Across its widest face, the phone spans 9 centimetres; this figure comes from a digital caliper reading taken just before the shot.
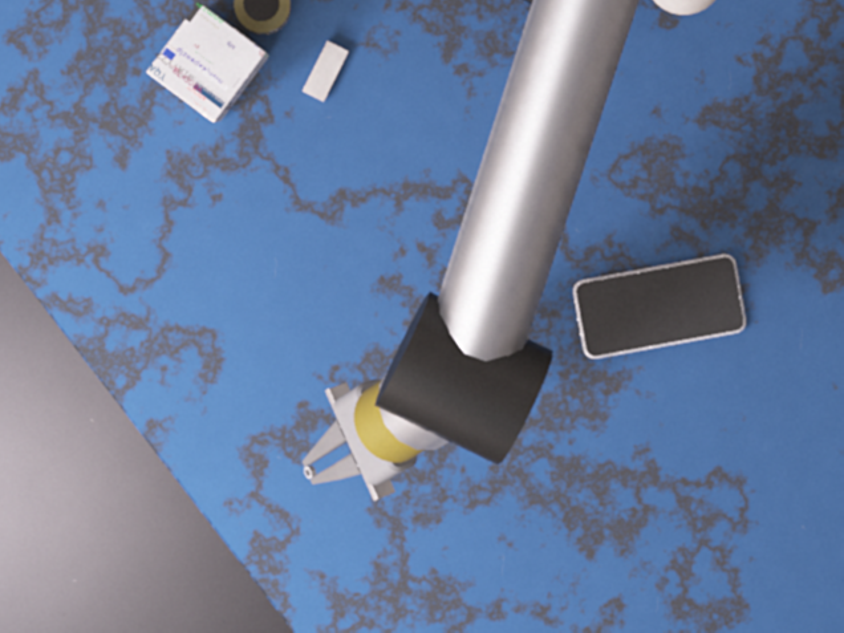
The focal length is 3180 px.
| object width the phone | 9 centimetres |
